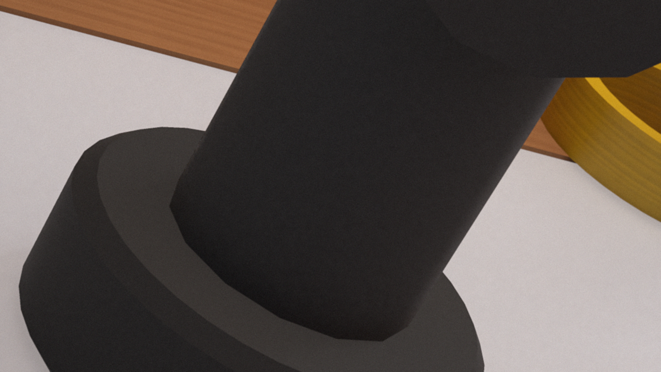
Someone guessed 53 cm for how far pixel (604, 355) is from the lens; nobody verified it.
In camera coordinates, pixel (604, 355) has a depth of 52 cm.
